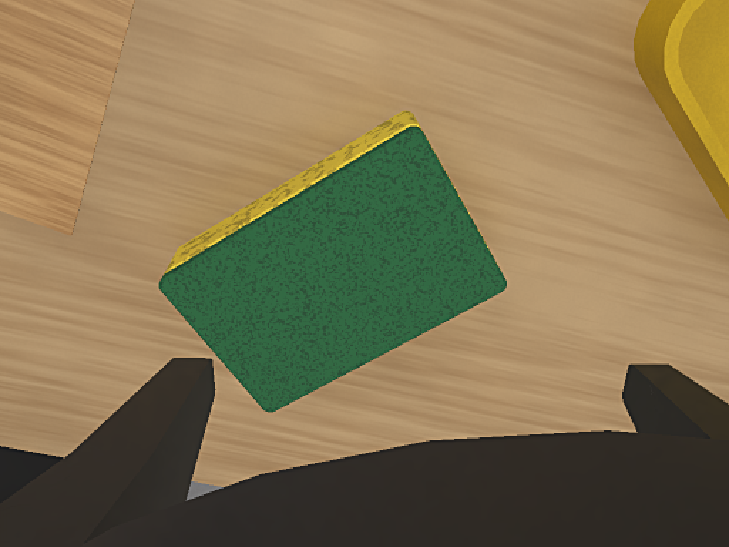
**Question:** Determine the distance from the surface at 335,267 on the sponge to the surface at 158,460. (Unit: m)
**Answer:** About 0.136 m

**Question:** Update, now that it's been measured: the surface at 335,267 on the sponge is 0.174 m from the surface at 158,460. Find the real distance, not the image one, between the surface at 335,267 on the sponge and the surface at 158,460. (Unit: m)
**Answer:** 0.174 m

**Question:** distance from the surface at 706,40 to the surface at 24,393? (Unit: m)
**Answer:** About 0.367 m

